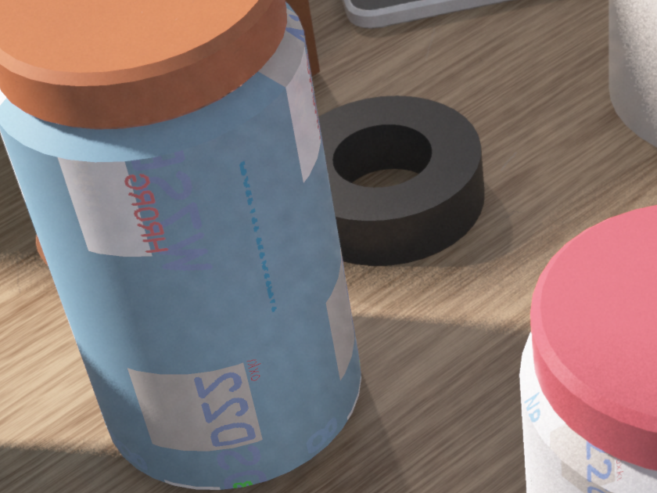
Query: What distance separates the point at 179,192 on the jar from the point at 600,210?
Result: roughly 7.2 inches
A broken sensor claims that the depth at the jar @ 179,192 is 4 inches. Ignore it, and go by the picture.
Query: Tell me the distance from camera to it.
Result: roughly 12.4 inches
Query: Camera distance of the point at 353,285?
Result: roughly 17.5 inches
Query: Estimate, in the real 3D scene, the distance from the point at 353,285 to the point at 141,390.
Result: roughly 4 inches
